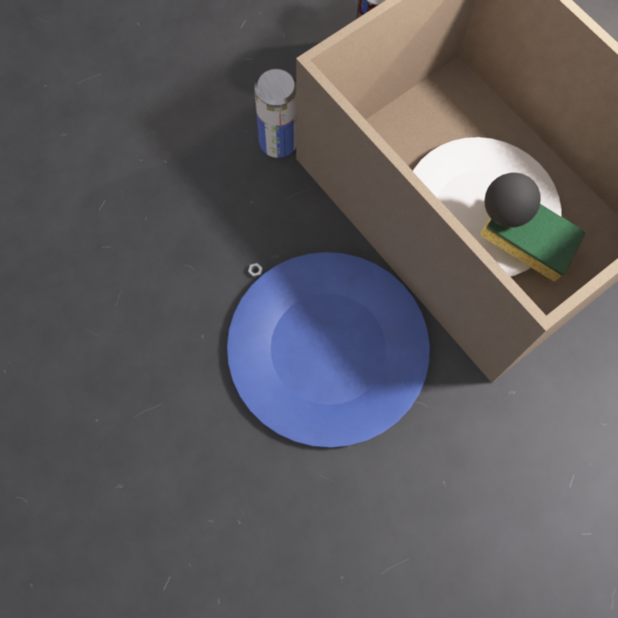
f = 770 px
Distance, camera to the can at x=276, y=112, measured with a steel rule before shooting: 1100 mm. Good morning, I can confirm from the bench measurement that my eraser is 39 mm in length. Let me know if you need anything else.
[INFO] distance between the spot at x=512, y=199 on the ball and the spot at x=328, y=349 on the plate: 332 mm
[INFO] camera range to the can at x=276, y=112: 1100 mm
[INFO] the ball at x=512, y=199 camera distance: 1047 mm
